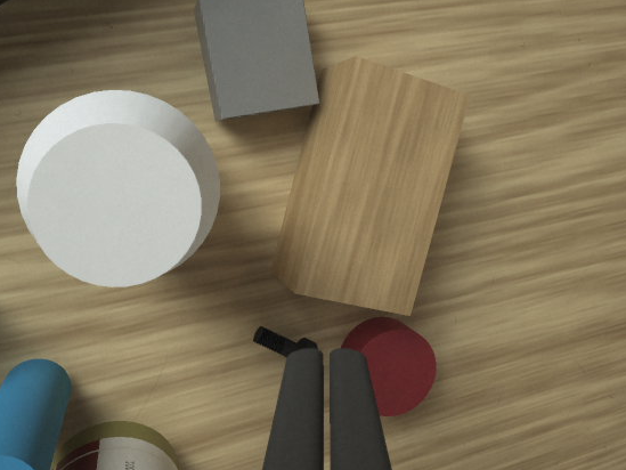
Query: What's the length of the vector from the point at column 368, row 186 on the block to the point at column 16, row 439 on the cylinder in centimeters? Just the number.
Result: 14.5
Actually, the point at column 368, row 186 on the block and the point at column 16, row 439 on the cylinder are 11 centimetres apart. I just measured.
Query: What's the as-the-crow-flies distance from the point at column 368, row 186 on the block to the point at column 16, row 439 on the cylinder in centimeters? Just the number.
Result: 11
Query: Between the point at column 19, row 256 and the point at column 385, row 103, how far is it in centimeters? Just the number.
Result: 11.8
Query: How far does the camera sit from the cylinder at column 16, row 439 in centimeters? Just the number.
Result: 13.7
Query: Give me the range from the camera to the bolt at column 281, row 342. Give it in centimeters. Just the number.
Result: 19.9
